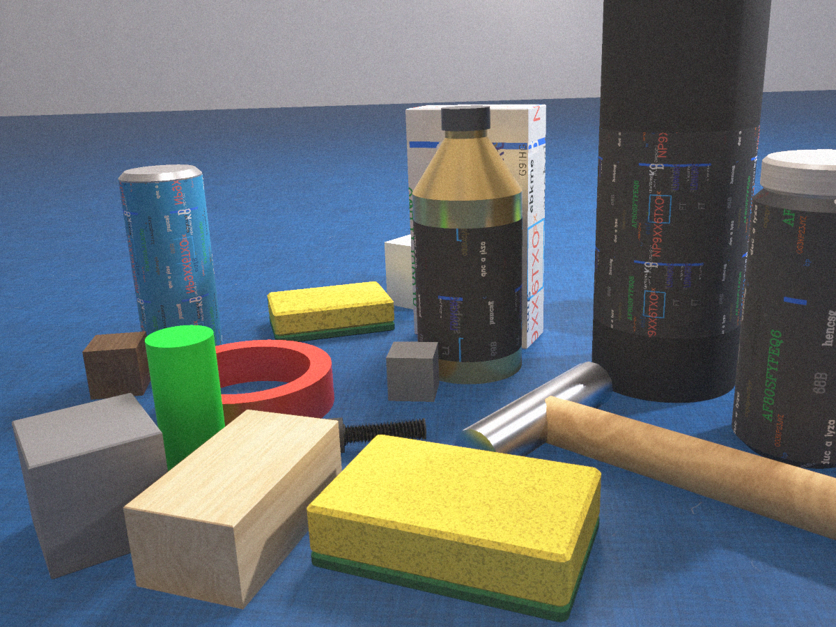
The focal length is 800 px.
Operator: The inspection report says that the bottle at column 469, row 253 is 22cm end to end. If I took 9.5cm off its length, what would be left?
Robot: That would be 12.5cm.
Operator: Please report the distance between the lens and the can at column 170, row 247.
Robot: 66.2cm from the camera.
